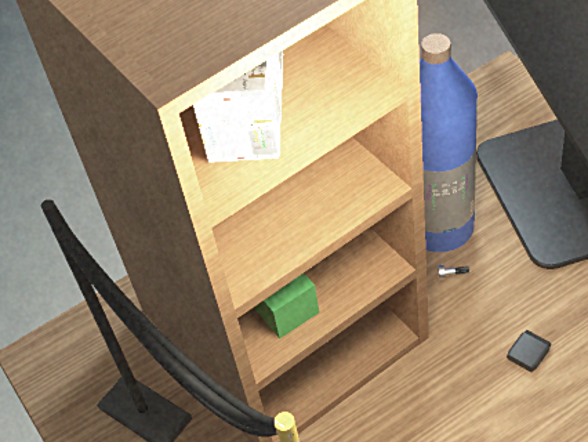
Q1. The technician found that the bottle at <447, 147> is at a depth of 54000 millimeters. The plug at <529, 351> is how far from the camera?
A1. I'd say 1234 millimeters.

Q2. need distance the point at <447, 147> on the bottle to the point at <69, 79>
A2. It's about 444 millimeters.

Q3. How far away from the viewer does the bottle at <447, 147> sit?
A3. About 1196 millimeters, going by the photo. Is 54000 millimeters a typo?

